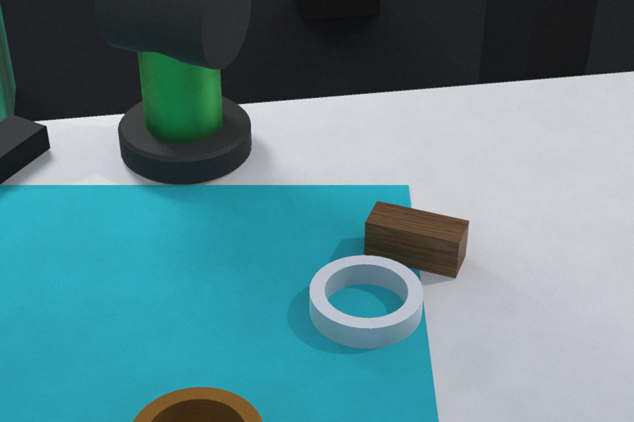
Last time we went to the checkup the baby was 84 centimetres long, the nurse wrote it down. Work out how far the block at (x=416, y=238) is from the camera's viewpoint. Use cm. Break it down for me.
True size ≈ 5.6 cm
Edges: (409, 267), (421, 210)
Size in pixels = √((421 - 409)² + (267 - 210)²) = 58 px
Focal length ≈ 1130 px
Distance = focal length · true size / size in pixels = 1130 · 5.6 / 58 = 109.1 cm
